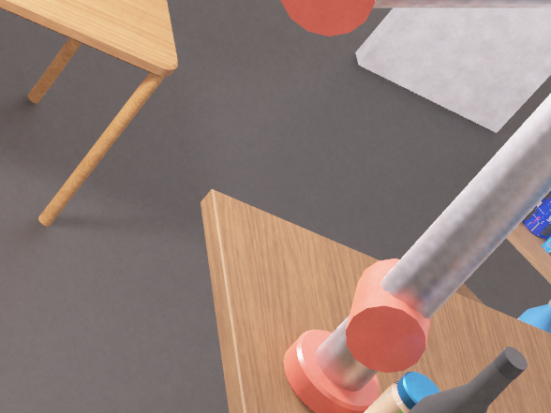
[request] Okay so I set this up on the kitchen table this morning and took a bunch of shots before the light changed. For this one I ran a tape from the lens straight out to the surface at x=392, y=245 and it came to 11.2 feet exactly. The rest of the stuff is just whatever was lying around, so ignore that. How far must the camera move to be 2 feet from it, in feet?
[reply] 9.2 feet
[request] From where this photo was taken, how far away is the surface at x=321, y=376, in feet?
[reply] about 5.4 feet
